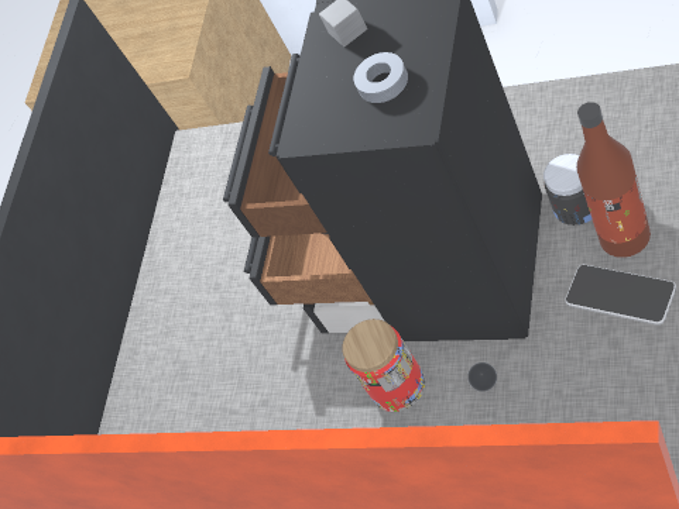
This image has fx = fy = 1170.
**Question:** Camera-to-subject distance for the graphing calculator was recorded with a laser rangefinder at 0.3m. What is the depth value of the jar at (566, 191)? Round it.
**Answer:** approx. 1.7m

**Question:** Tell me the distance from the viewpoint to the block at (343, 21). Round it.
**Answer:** approx. 1.5m

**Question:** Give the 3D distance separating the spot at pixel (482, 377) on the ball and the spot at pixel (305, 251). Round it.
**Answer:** approx. 0.4m

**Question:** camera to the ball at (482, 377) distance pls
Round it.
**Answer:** approx. 1.7m

